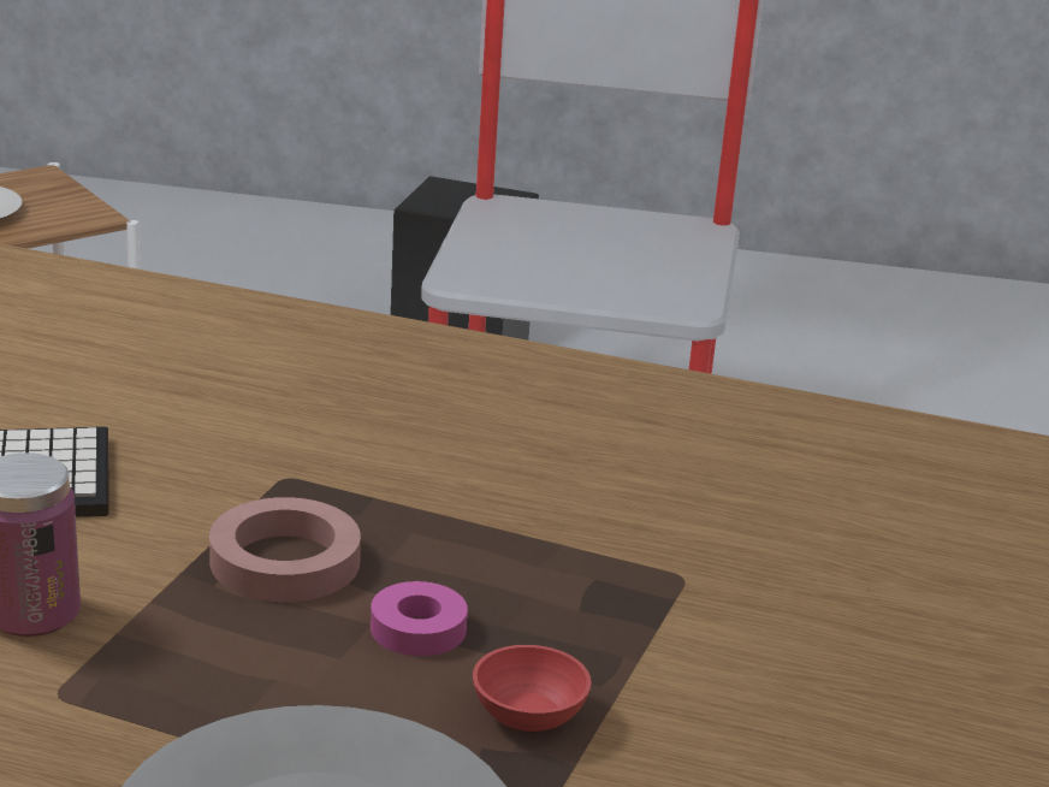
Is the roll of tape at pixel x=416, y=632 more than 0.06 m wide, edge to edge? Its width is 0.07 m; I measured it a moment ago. yes
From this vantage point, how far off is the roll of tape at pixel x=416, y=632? Depth: 1.4 m.
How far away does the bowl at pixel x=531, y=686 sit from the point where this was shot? That's 1.37 m.
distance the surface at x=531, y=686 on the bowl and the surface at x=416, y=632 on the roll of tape I get 0.09 m.
